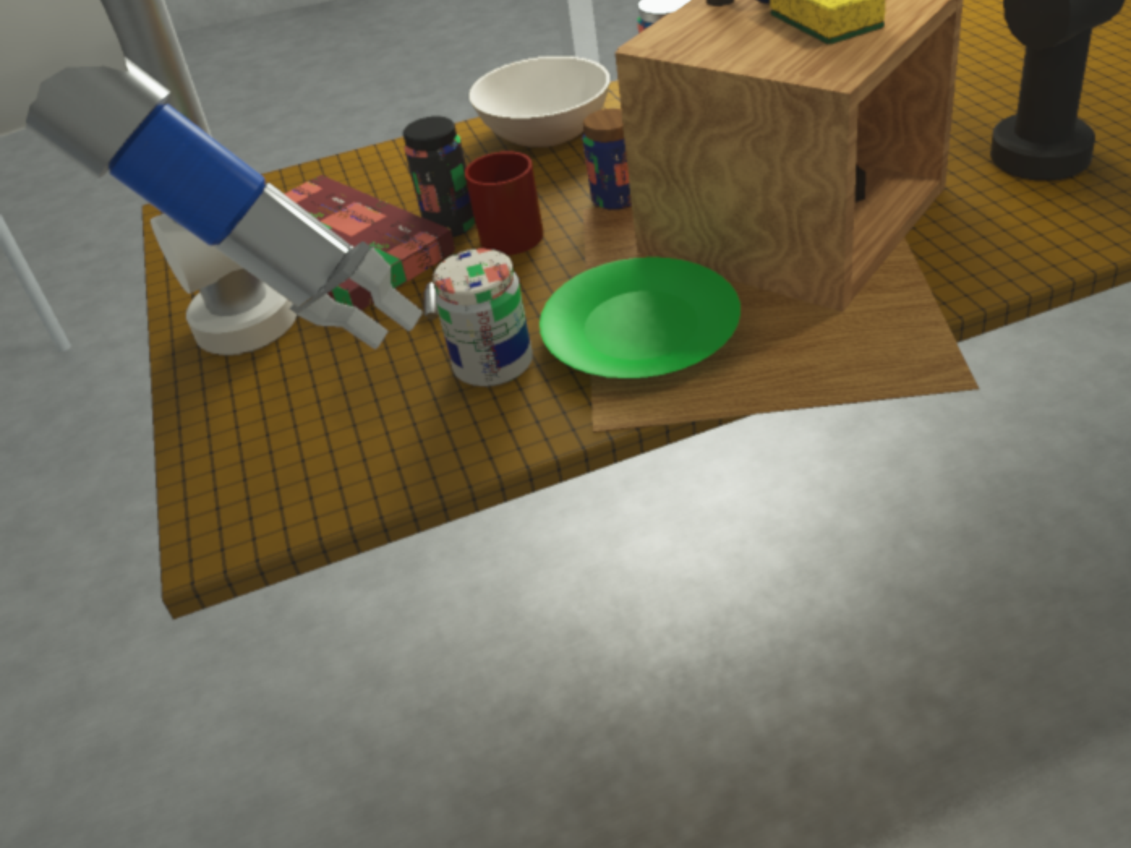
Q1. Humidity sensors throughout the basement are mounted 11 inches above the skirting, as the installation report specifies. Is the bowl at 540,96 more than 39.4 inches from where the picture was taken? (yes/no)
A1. yes

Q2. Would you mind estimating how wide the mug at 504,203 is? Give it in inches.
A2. Approximately 2.7 inches.

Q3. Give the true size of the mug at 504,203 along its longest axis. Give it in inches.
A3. 4.5 inches.

